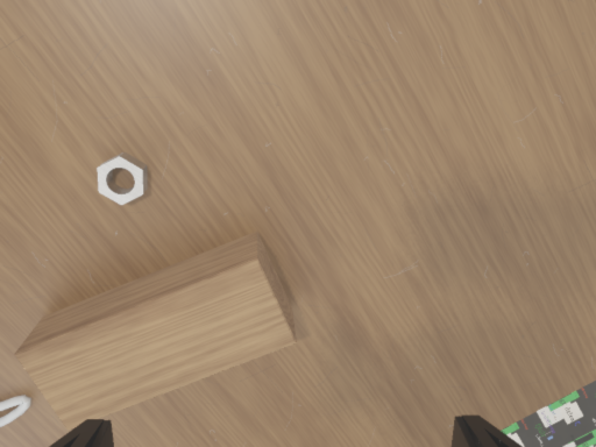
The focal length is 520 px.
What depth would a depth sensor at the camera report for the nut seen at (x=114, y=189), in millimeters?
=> 314 millimeters
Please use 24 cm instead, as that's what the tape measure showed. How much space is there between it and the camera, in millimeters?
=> 240 millimeters
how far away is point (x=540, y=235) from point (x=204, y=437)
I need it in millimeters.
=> 215 millimeters
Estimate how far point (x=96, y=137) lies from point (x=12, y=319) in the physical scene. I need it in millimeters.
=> 106 millimeters
